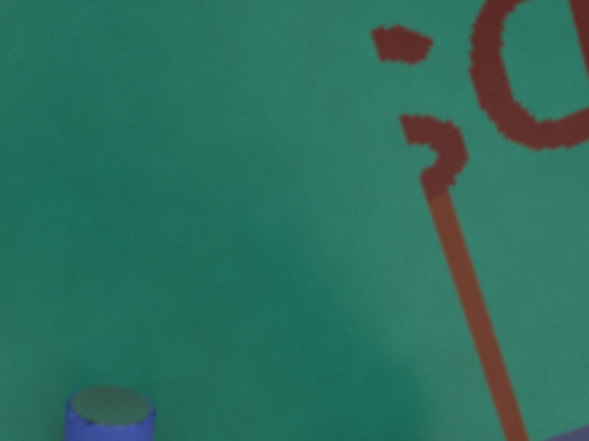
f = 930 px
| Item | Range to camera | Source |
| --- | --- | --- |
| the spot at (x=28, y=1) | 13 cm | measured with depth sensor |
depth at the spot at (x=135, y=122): 13.8 cm
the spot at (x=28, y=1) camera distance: 13 cm
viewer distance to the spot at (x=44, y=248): 14.1 cm
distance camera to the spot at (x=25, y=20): 13.1 cm
